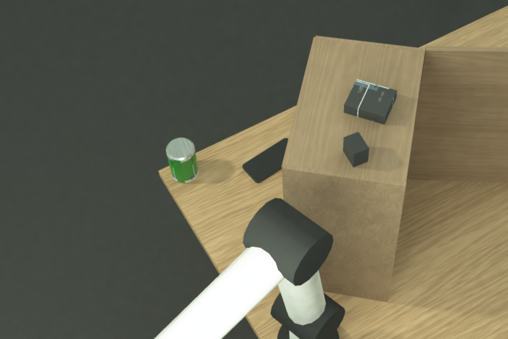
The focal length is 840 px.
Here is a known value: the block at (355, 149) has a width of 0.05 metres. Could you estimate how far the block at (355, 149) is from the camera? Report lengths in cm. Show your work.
Real size = 5.0 cm (from the question)
Endpoints: (345, 154), (366, 144)
Size in pixels = sqrt((366 - 345)**2 + (154 - 144)**2) = 23 px
Depth = focal length * real size / size in pixels = 840 * 5.0 / 23 = 182.6 cm
